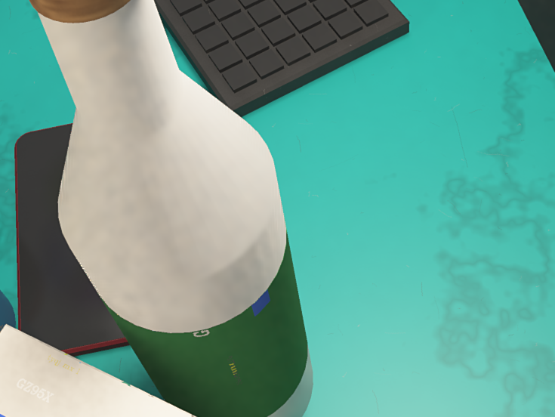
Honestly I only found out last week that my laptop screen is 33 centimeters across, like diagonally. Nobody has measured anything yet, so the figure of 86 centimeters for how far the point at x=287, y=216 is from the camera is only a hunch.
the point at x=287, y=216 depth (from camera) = 51.6 centimeters.
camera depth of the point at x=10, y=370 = 32.2 centimeters.
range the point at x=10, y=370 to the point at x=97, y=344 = 15.6 centimeters.
